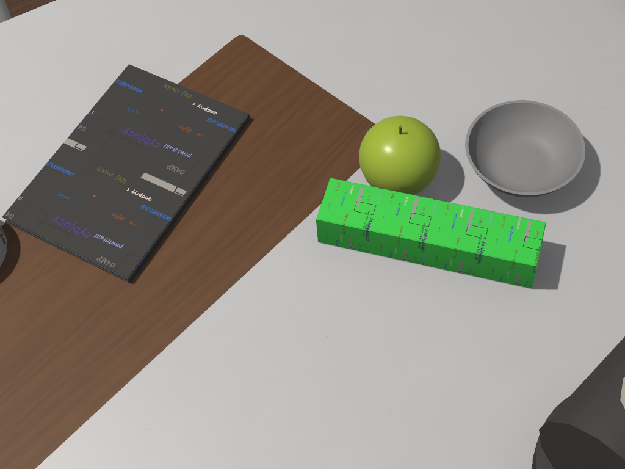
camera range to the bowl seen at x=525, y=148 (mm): 1041
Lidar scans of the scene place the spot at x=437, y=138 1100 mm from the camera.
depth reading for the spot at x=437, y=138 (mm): 1100
